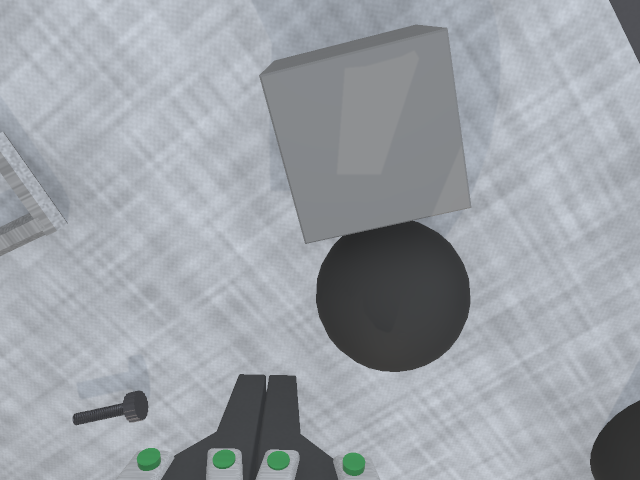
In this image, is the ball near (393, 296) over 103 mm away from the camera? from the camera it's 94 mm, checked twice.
No.
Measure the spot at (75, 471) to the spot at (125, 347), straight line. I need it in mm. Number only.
47
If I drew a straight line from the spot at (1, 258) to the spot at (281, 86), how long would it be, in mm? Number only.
87
